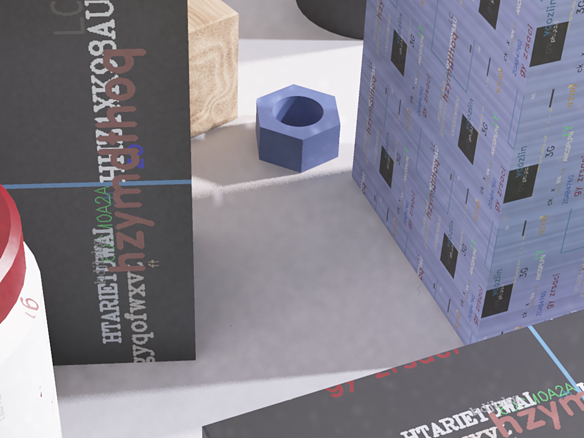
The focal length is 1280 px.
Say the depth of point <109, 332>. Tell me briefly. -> 41.8 centimeters from the camera.
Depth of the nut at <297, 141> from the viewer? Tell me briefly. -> The depth is 49.7 centimeters.
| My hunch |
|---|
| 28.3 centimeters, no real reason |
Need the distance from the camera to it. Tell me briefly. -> The camera is 49.7 centimeters from the nut at <297, 141>.
